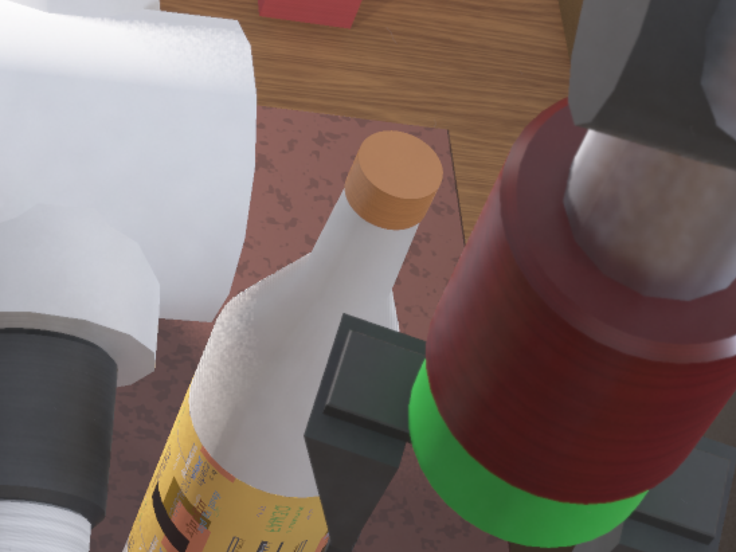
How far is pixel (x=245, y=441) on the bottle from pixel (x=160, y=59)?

17.3 cm

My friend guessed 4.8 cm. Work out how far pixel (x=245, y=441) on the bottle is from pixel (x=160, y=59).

17.3 cm

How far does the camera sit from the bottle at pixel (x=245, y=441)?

89.5 cm

